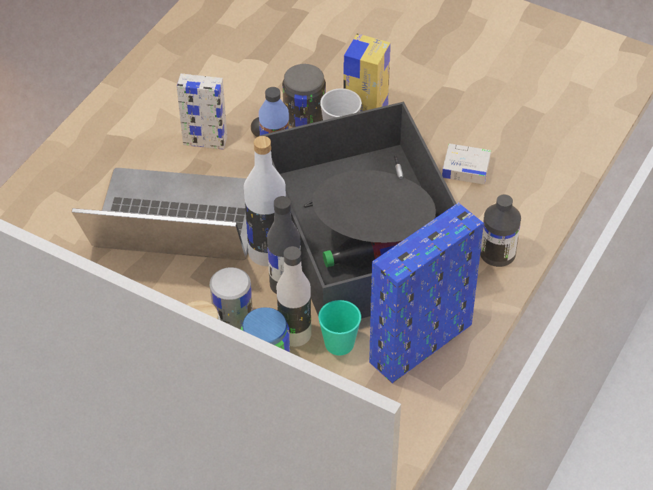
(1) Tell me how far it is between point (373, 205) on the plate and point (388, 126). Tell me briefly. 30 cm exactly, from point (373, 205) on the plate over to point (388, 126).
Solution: 30 cm
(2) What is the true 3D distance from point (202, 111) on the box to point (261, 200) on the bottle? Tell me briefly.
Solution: Straight line: 43 cm.
